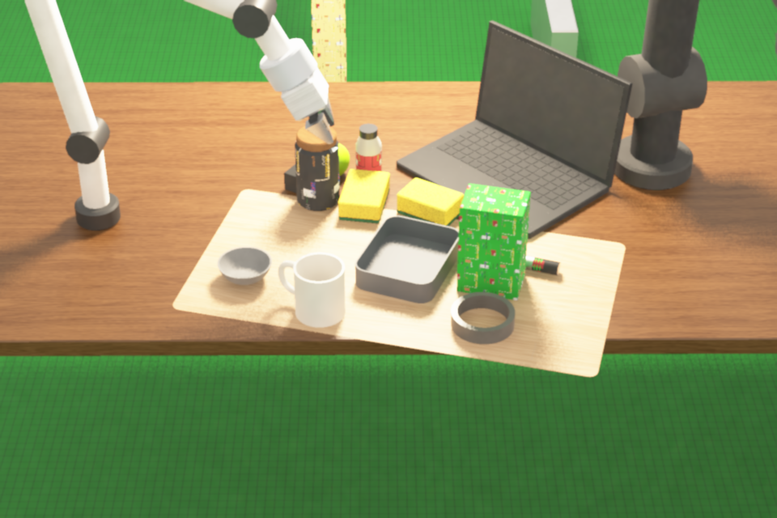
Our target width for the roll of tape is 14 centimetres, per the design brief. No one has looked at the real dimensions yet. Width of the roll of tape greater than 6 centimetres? yes
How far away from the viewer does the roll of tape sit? about 214 centimetres
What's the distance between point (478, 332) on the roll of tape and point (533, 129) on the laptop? about 53 centimetres
